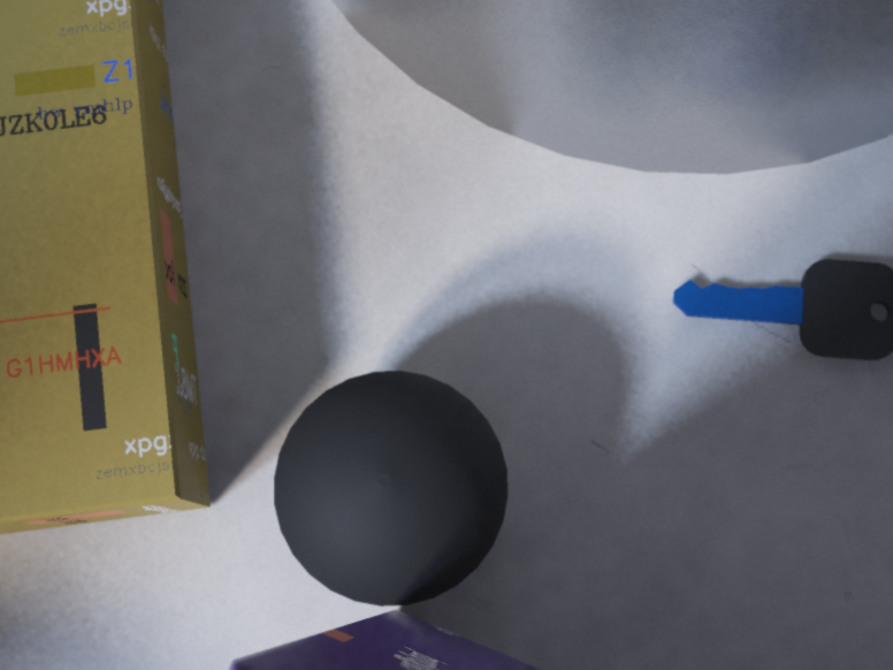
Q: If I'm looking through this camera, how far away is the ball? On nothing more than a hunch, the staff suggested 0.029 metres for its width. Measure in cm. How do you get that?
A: True span ≈ 4.1 cm
Edge pixels: (274, 488), (508, 488)
Apparent span = 508 − 274 = 234 px
Focal length ≈ 1540 px
Distance = focal length × true span / apparent span = 1540 × 4.1 / 234 = 27.0 cm
